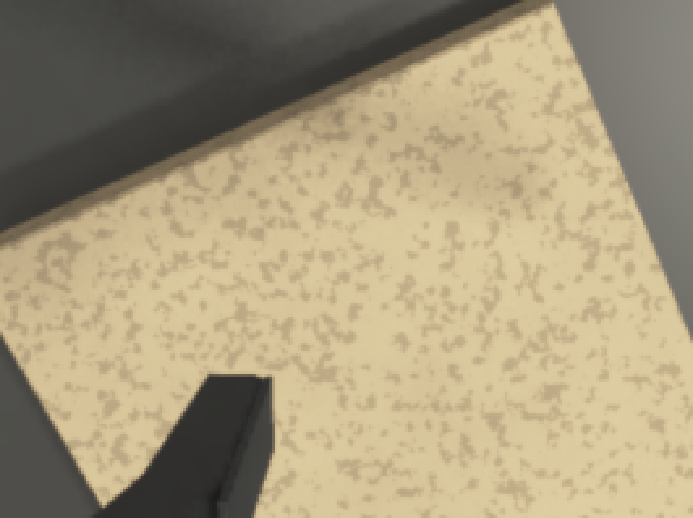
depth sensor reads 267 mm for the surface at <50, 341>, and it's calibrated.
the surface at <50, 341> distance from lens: 267 mm
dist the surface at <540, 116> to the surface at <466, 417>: 70 mm
